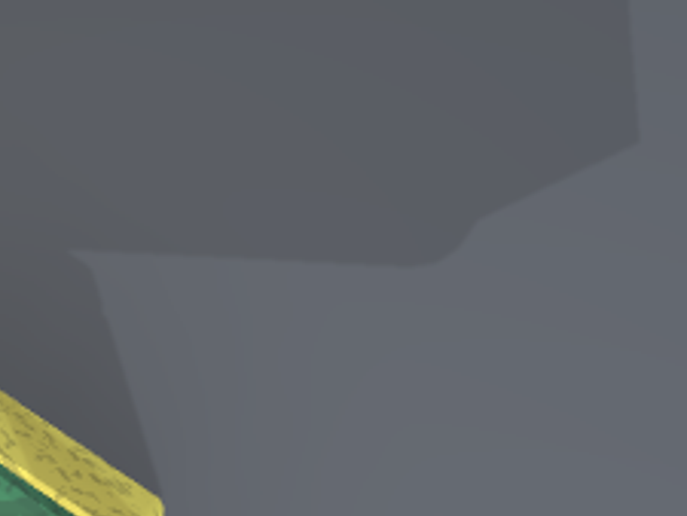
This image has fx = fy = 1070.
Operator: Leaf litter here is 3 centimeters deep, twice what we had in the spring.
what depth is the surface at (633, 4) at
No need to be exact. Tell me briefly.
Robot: That's 16 centimeters.
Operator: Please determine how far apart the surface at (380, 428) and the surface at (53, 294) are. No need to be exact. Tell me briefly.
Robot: Roughly 5 centimeters.
